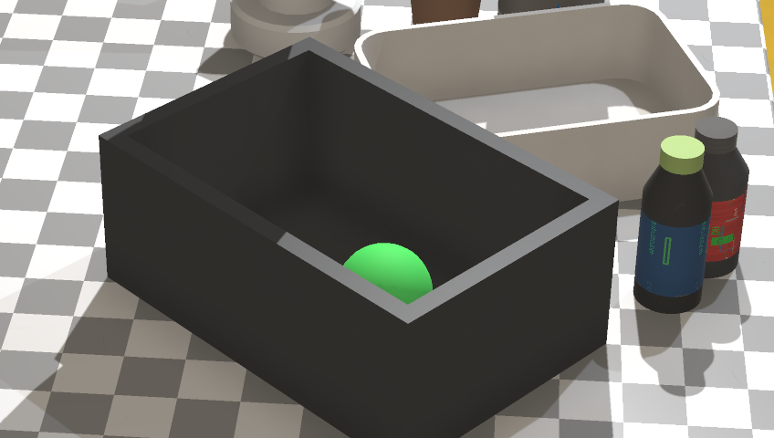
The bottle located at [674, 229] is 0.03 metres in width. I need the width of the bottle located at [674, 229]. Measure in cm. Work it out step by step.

Physical span = 3.0 cm (as stated)
There's nothing to calculate: the width is 3.0 cm.
